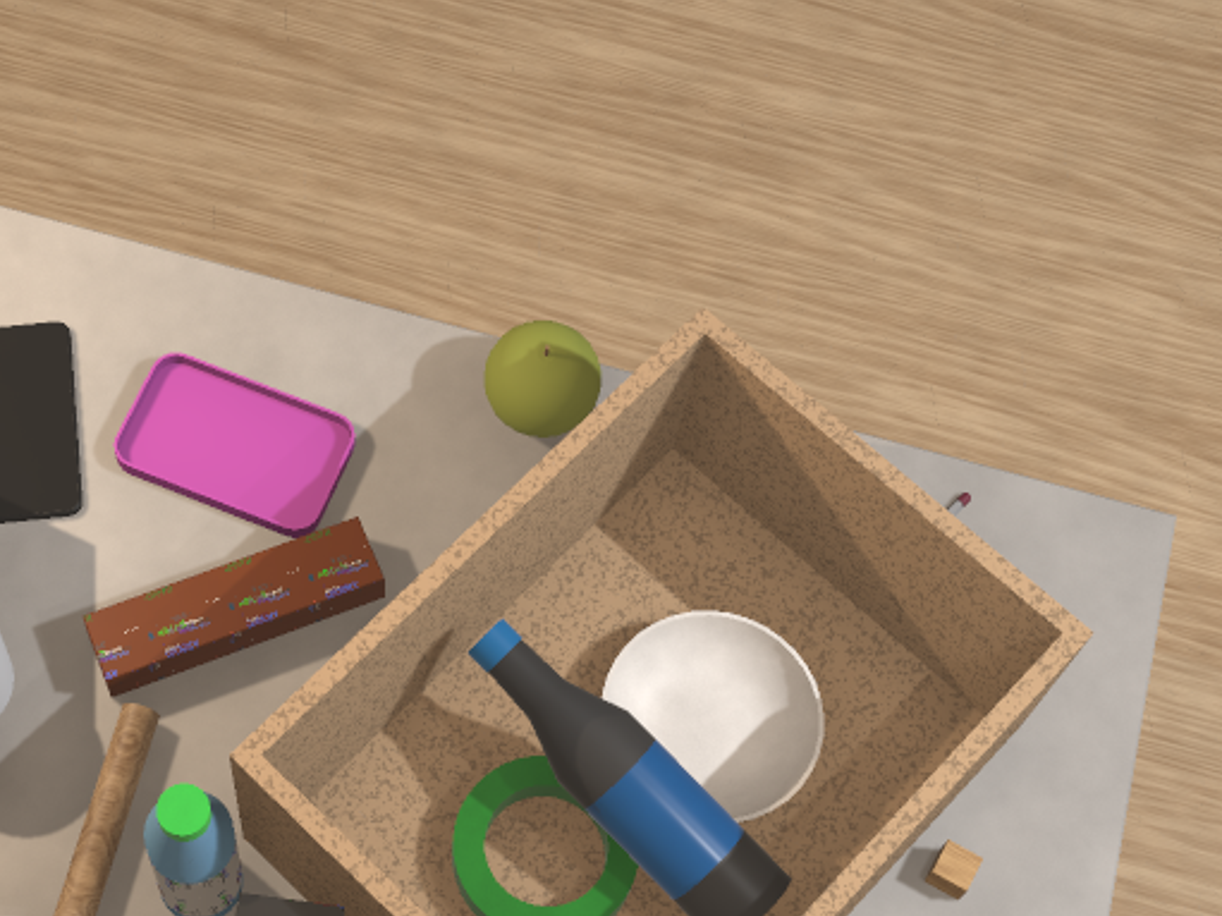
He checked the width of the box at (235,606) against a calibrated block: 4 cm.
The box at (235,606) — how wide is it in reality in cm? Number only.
4
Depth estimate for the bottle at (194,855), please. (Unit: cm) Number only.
102
